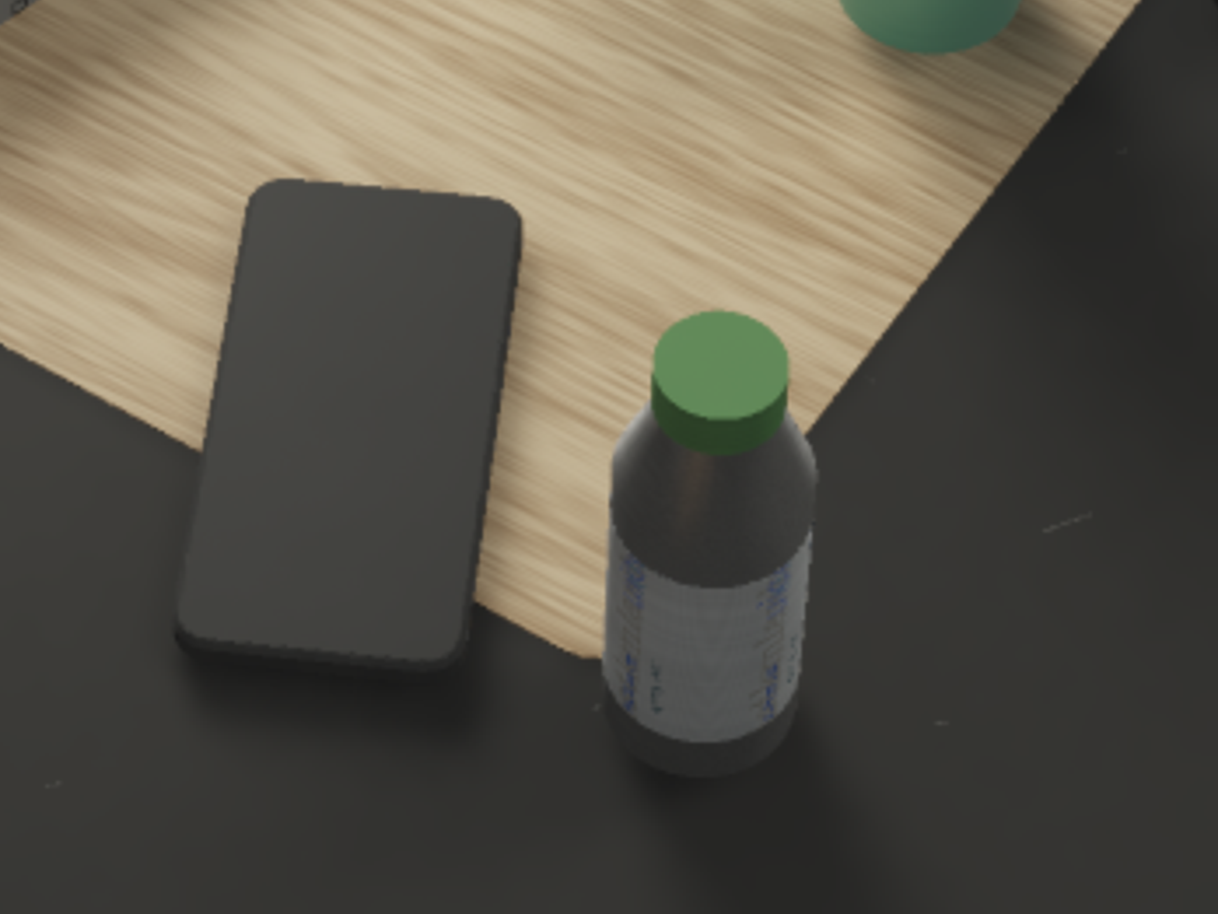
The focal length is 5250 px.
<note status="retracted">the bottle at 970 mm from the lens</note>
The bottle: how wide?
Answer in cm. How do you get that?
Depth ≈ 117.8 cm
Edges: (611, 539), (810, 549)
Apparent size = sqrt((810 - 611)^2 + (549 - 539)^2) = 199 px
Physical size = depth * apparent size / focal length = 117.8 * 199 / 5250 = 4.5 cm
